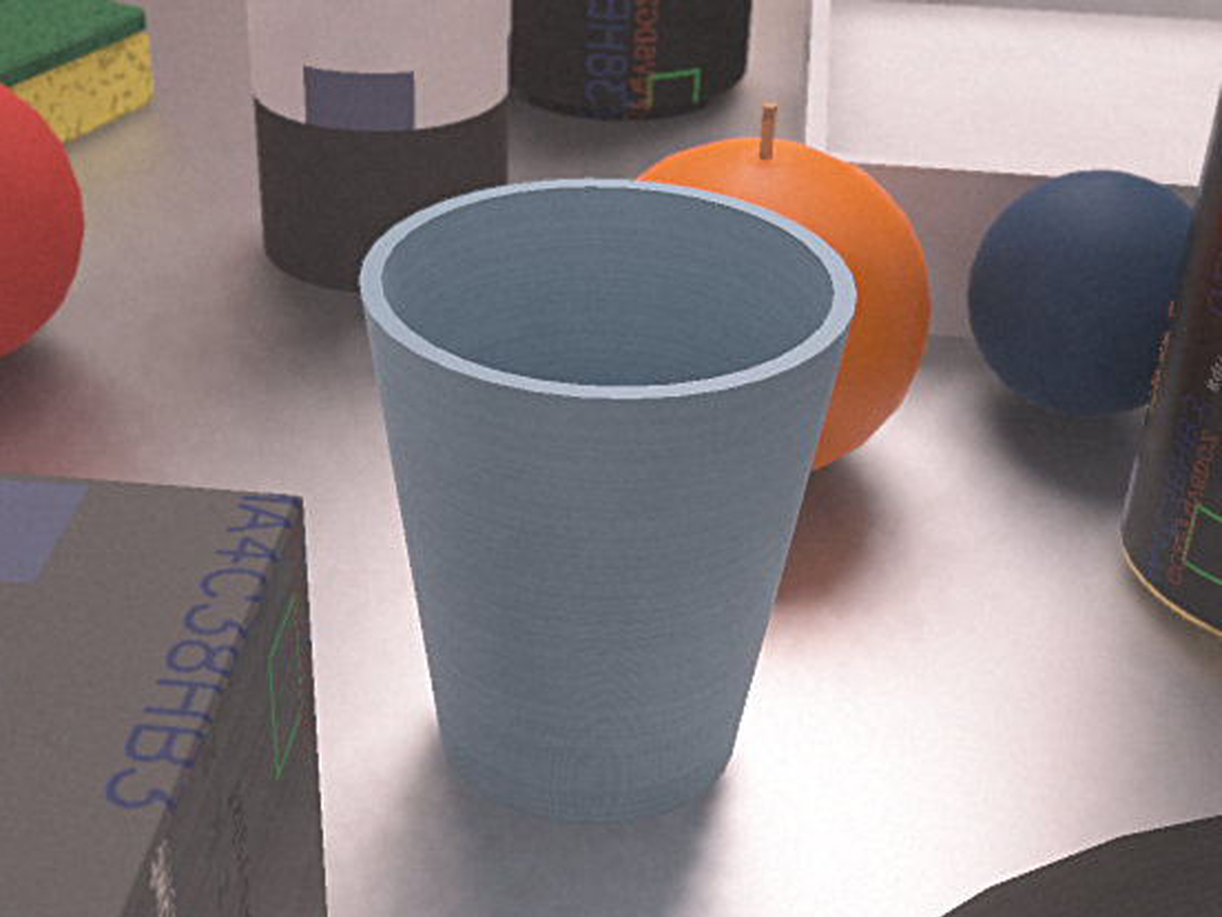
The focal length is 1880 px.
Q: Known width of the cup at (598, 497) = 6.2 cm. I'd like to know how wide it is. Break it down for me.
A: True size = 6.2 cm, as given
No estimate is needed, so the answer is 6.2 cm.
